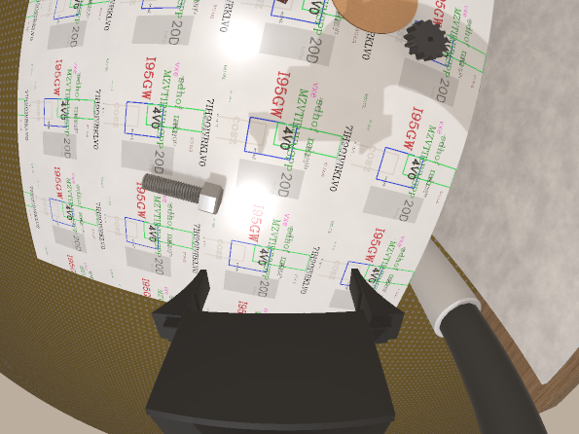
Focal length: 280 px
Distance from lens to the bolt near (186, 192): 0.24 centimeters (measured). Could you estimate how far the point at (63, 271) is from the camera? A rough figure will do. 133 centimeters
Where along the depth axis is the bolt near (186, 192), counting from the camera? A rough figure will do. About 30 centimeters, going by the photo. Is 0.24 centimeters a typo?
